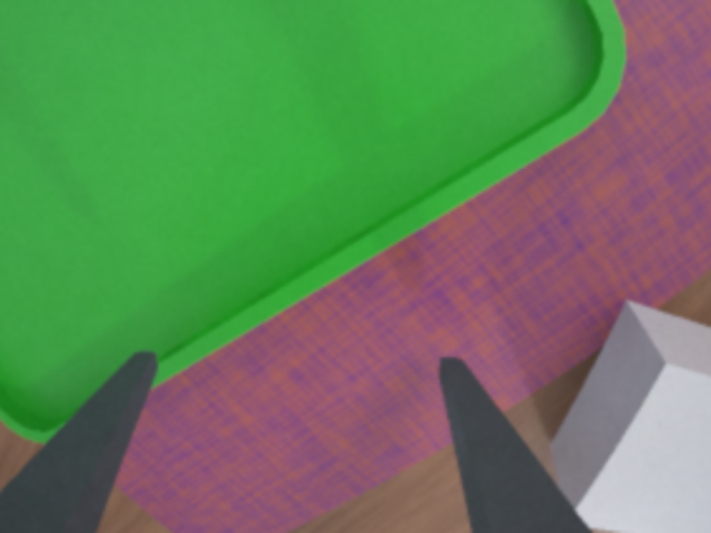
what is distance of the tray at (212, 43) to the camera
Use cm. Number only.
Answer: 13.9
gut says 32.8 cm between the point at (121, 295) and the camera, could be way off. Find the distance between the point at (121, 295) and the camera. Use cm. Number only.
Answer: 17.1
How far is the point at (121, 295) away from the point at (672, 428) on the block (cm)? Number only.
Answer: 15.9
